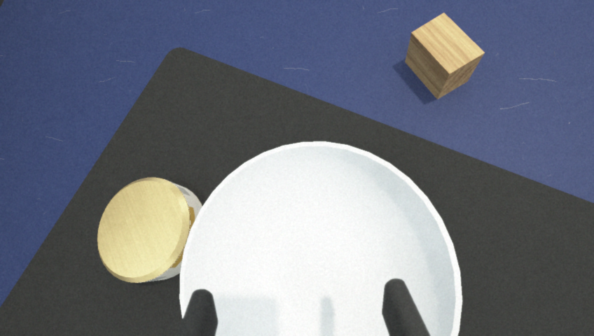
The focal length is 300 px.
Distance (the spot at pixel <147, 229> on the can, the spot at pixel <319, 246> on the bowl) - 14 cm
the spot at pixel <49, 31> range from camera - 39 cm
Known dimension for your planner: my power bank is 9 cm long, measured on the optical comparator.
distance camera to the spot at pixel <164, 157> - 30 cm
